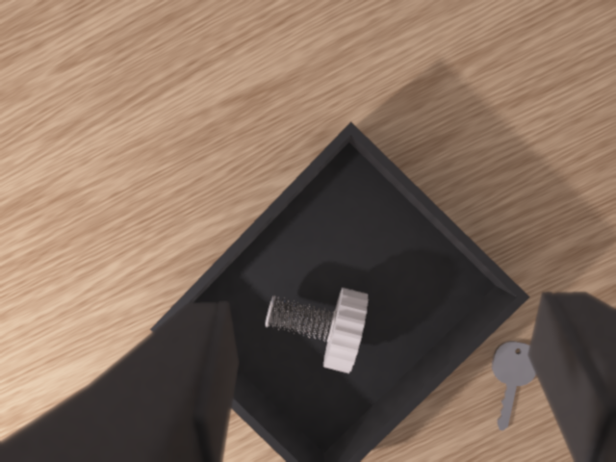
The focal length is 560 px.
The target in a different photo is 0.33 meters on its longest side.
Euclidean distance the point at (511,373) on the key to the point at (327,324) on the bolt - 0.13 meters
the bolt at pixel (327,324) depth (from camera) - 0.33 meters
